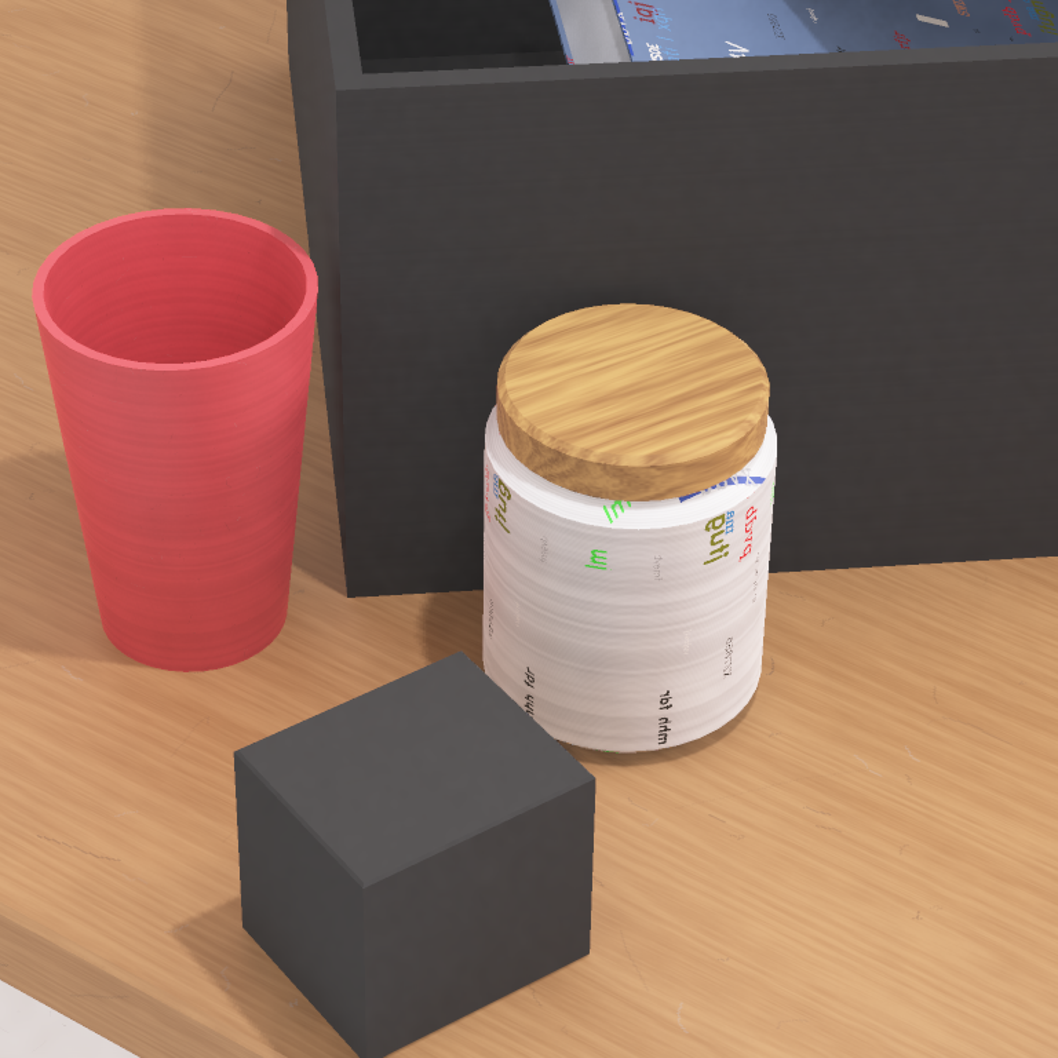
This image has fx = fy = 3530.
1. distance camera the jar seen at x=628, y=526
Depth: 35.8 inches.
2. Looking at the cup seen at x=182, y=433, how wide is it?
That'd be about 2.6 inches.
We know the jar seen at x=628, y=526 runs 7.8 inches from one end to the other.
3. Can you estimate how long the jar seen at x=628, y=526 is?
7.8 inches, going by the figure you gave.
